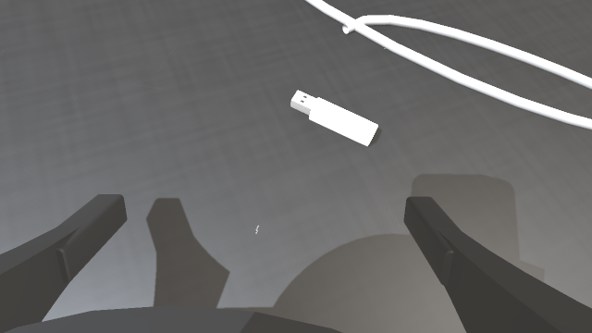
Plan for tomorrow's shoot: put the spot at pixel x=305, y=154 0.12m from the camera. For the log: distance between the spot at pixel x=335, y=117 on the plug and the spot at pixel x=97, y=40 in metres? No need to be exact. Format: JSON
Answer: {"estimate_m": 0.14}
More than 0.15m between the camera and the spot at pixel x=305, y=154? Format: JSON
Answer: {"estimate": true}
